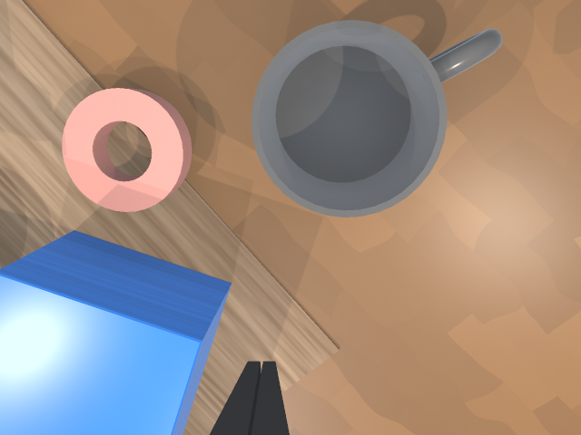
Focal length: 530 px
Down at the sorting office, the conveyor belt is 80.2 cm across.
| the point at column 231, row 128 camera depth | 29.3 cm. |
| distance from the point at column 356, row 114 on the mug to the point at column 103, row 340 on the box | 16.9 cm. |
